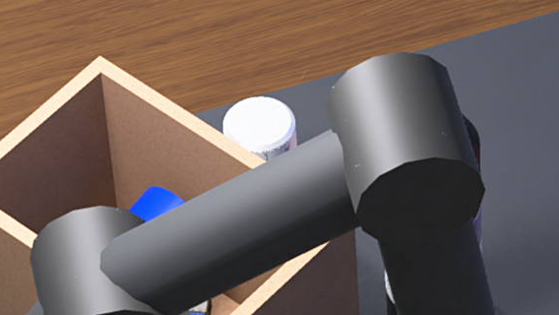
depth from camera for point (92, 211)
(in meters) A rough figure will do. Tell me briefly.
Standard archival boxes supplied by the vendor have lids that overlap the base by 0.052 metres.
The camera sees point (92, 211) at a depth of 3.2 metres.
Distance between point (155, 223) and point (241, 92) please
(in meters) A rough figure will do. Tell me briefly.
The straight-line distance between point (155, 223) and point (241, 92) is 2 metres.
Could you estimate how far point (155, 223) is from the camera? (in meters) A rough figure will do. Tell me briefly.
The z-distance from the camera to point (155, 223) is 3.2 metres.
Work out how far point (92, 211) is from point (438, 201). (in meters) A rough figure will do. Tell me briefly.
Point (92, 211) and point (438, 201) are 0.3 metres apart.
